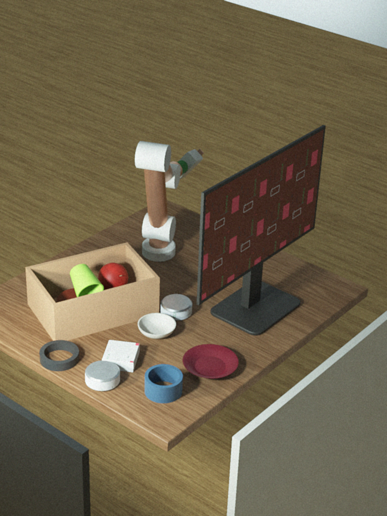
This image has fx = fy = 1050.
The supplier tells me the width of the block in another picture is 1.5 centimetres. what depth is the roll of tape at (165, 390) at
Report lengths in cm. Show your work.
Real size ≈ 9.0 cm
Endpoints: (144, 383), (182, 383)
Size in the image = 182 - 144 = 38 px
Depth = focal length × real size / size in the image = 1050 × 9.0 / 38 = 248.7 cm
